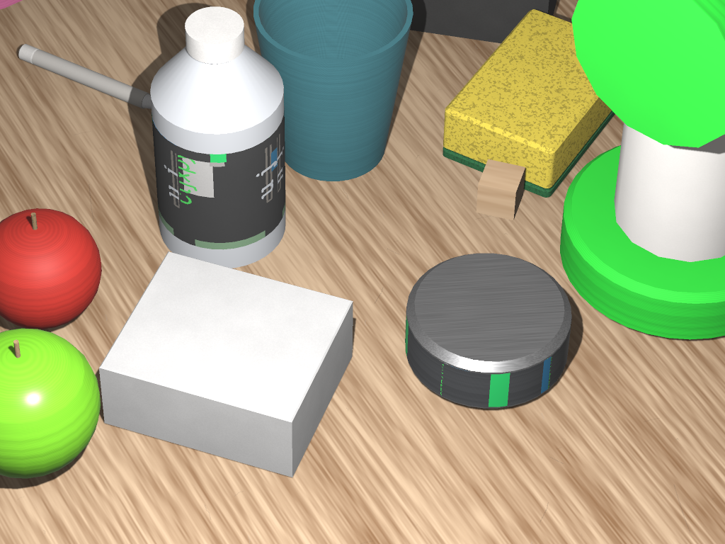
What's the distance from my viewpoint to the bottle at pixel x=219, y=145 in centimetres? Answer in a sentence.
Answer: Measured from the camera, the bottle at pixel x=219, y=145 is 119.6 centimeters away.
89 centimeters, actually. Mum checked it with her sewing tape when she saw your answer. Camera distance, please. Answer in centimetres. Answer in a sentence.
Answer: The depth at the bottle at pixel x=219, y=145 is 89 centimeters.
